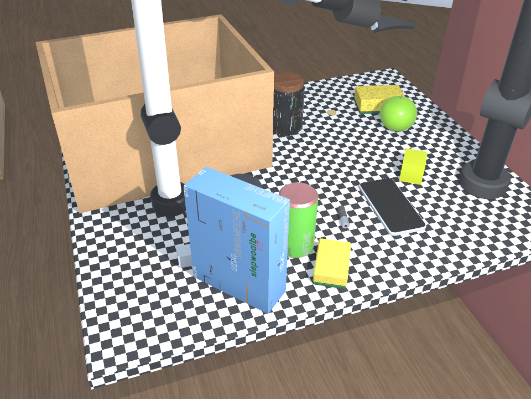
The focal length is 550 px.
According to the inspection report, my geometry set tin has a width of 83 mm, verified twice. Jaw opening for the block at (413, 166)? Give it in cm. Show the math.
Depth: about 110.3 cm
Edge pixels: (403, 164), (424, 168)
Size in the image = sqrt((424 - 403)^2 + (168 - 164)^2) = 21 px
Actual size = depth * size in the image / focal length = 110.3 * 21 / 550 = 4.2 cm
